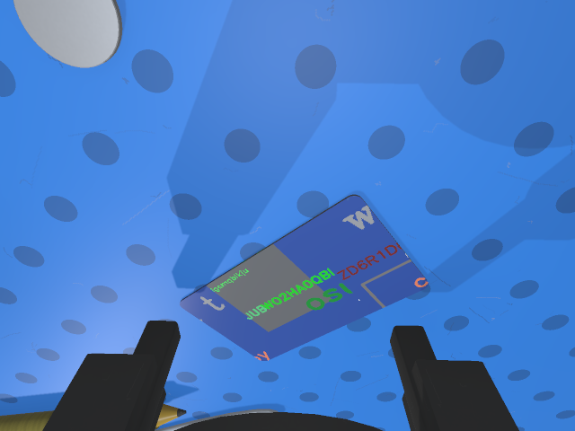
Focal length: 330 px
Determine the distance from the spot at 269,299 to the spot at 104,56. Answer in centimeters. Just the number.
9.7

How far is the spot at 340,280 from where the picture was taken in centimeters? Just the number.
12.8

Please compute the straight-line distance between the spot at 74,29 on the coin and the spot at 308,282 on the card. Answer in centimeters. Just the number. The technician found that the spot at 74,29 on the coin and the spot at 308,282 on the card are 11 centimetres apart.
11

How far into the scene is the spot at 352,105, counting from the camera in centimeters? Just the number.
9.6

